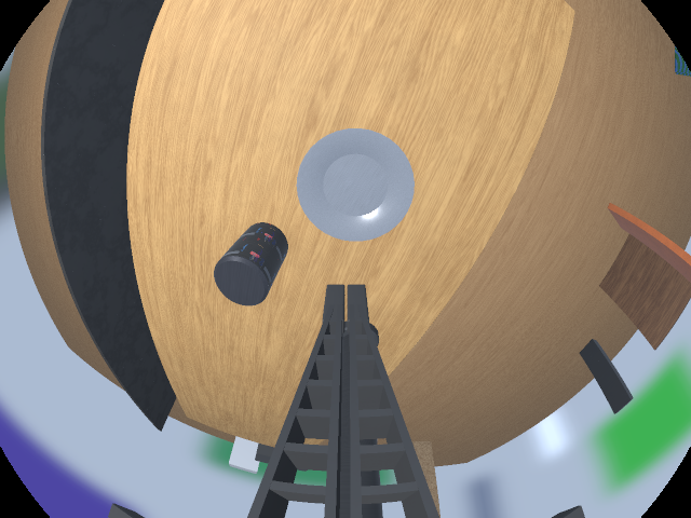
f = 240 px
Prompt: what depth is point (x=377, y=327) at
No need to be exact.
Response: 45 cm.

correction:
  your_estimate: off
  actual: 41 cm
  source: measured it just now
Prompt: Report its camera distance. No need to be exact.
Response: 41 cm.

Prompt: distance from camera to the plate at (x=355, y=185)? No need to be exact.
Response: 29 cm.

